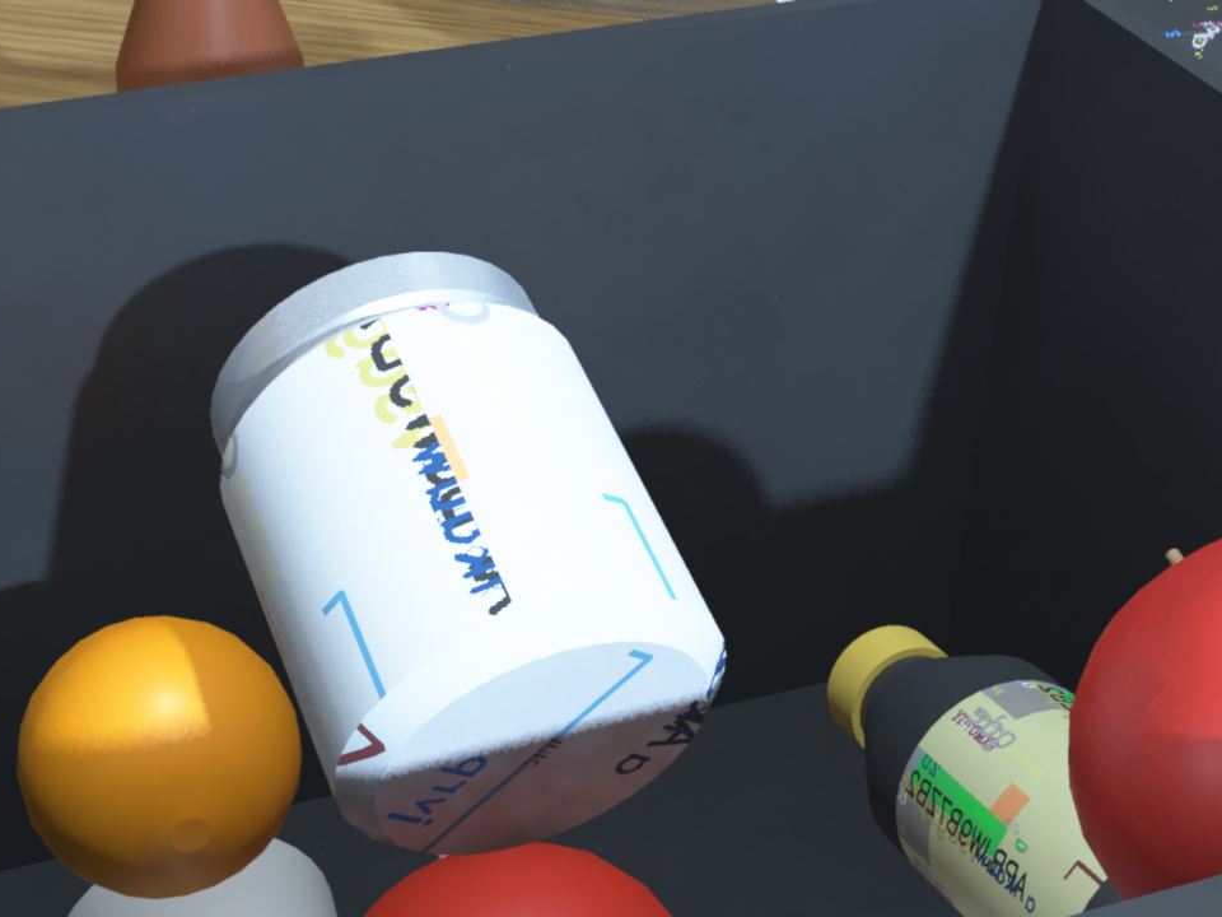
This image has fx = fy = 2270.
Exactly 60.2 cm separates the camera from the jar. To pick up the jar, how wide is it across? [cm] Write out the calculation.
Depth ≈ 60.2 cm (your figure)
Edge pixels: (276, 642), (628, 458)
Span in pixels = √((628 − 276)² + (642 − 458)²) = 397 px
True span = depth × span in pixels ÷ focal length = 60.2 × 397 ÷ 2270 = 10.5 cm
